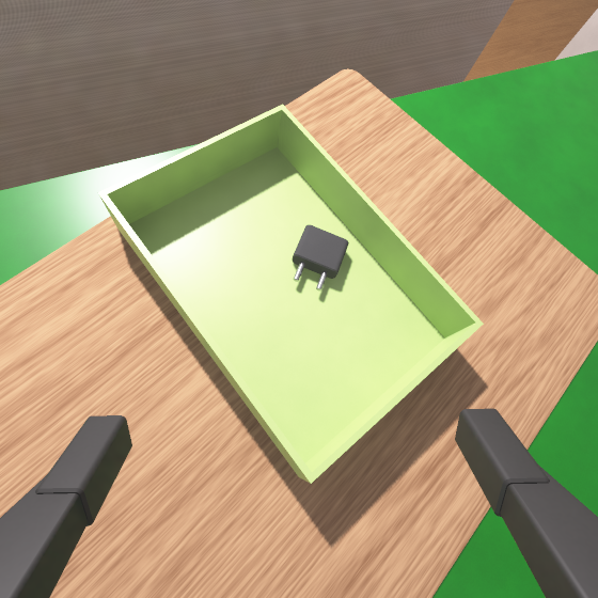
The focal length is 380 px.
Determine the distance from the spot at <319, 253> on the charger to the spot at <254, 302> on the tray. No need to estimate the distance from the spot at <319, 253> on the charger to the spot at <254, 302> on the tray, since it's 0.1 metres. 0.1 metres
